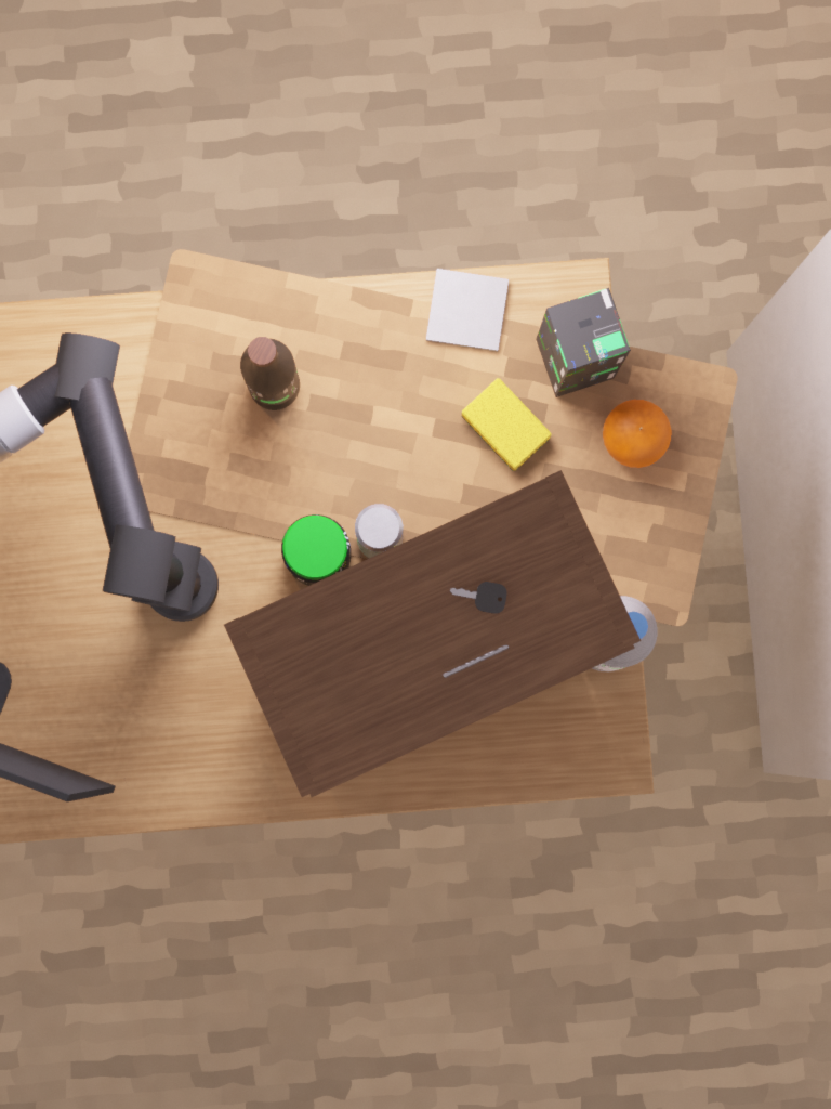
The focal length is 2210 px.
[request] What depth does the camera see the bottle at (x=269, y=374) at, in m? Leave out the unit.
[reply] 2.4
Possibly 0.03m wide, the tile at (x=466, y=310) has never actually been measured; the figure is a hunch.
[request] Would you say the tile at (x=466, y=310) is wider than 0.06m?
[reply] yes
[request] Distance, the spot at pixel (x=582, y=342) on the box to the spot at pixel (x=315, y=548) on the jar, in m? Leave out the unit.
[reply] 0.38
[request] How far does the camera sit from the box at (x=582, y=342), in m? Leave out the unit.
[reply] 2.39
